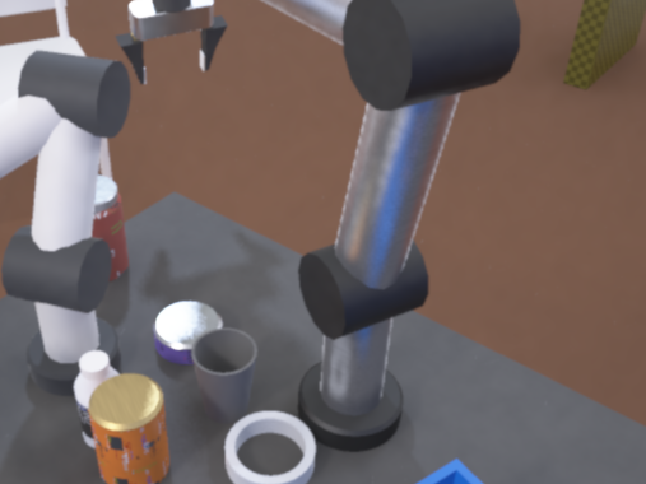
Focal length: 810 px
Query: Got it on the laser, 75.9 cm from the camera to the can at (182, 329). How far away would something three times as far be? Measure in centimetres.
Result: That would be 227.7 cm.
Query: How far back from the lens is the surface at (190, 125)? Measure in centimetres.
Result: 230.7 cm.
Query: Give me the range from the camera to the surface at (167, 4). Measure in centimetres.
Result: 78.9 cm from the camera.
